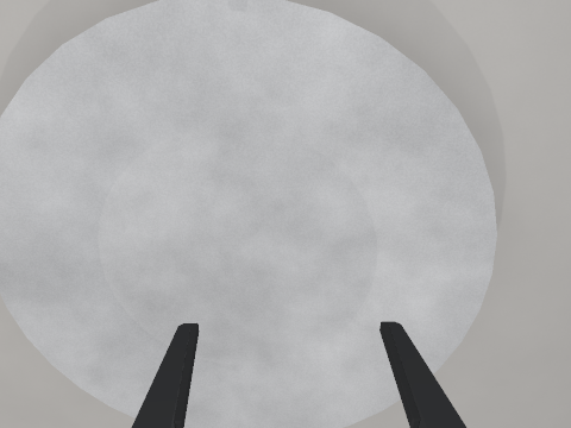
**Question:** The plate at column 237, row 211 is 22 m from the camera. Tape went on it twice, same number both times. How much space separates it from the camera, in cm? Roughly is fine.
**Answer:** I think there's been a mix-up: it looks like 22 centimeters, not 22 m.

